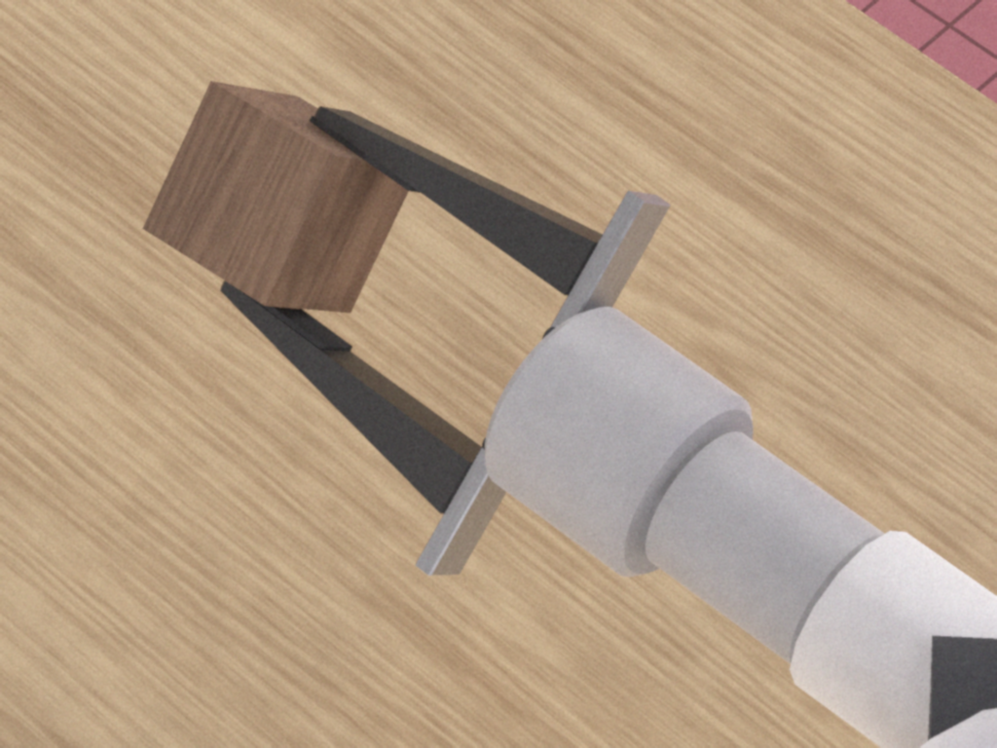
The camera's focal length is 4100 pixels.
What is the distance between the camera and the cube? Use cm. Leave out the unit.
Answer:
113.7
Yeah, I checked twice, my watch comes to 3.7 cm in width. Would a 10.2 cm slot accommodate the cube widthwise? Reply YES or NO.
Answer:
YES.
